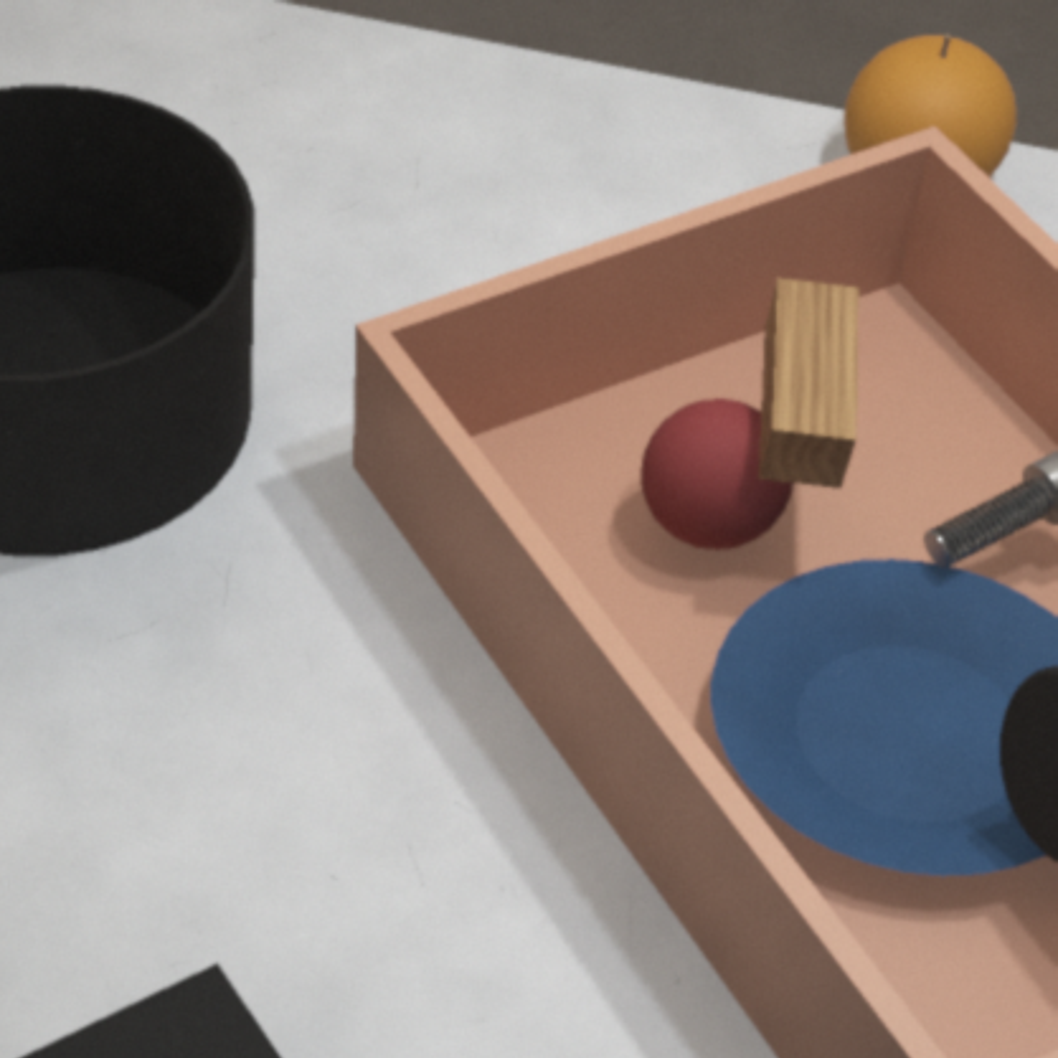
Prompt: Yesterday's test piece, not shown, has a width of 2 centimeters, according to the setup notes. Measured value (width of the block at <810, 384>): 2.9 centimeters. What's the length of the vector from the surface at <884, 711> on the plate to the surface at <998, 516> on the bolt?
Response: approx. 7.8 centimeters

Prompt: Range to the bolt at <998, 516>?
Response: approx. 86.7 centimeters

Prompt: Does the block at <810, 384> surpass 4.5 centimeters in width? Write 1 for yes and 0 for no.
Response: 0

